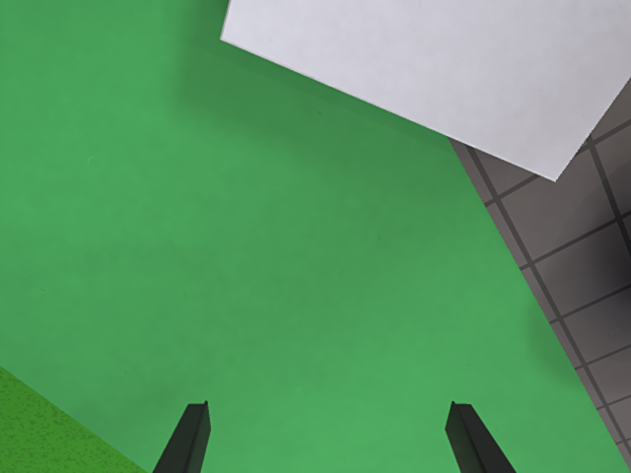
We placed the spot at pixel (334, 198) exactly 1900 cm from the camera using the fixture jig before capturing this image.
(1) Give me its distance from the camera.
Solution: About 19.6 cm, going by the photo. Is 1900 cm a typo?
